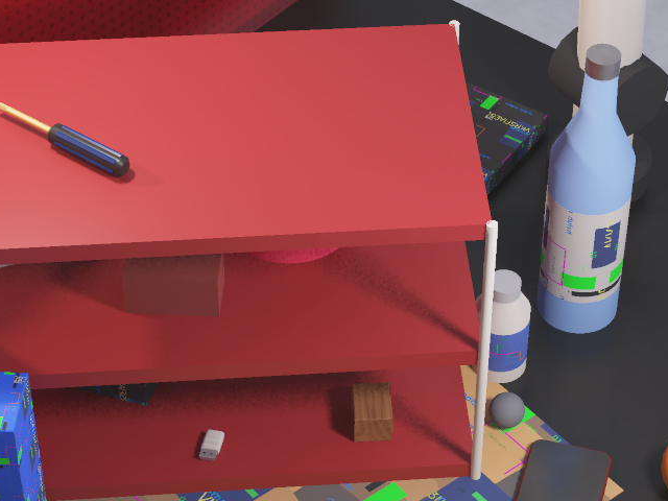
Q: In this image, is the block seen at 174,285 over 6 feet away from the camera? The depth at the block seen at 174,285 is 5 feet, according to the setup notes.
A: no
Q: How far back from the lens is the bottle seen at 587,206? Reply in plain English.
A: 5 feet from the camera.
